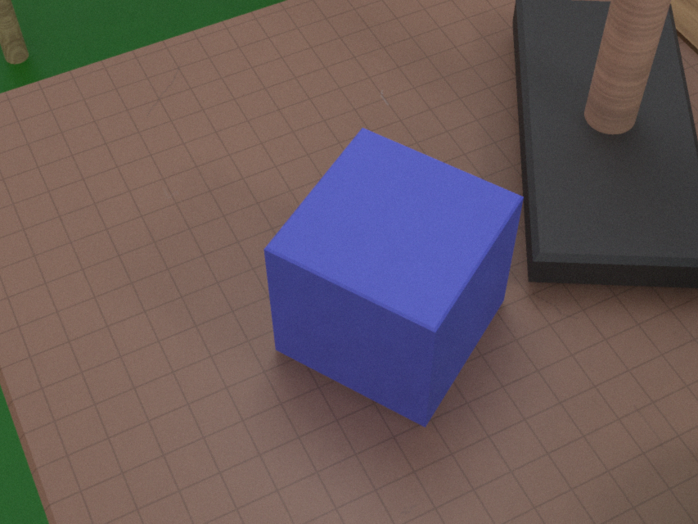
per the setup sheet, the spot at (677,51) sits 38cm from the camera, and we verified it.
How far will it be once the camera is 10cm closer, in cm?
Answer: 28
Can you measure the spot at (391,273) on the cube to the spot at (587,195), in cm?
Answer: 9
